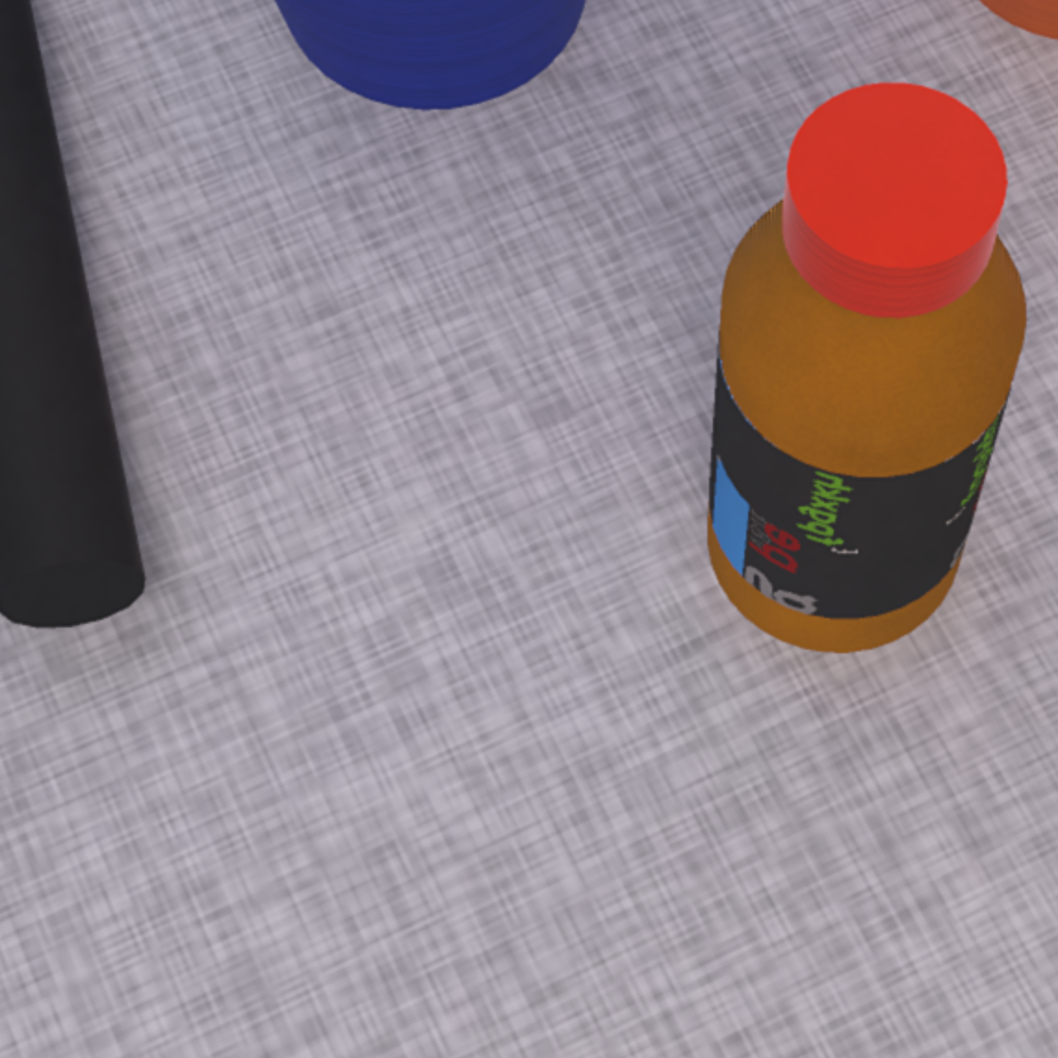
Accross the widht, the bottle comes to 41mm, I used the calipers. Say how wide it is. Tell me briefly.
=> The true width of the bottle is 41mm.
